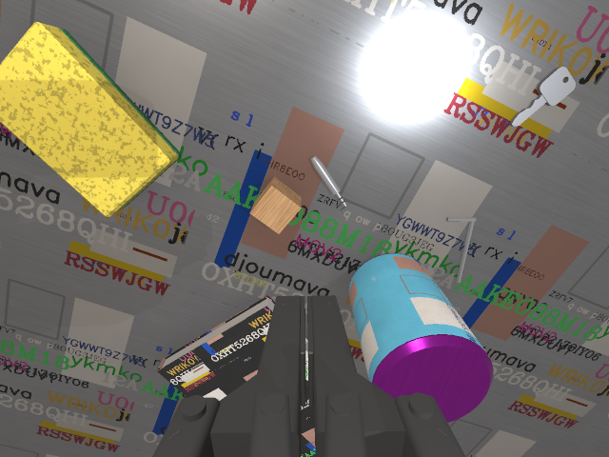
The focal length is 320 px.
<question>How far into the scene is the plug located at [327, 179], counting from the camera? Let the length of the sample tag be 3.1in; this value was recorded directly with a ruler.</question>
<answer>9.7in</answer>
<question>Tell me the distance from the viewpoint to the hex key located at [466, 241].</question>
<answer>10.8in</answer>
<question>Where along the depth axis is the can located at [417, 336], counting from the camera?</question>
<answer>7.2in</answer>
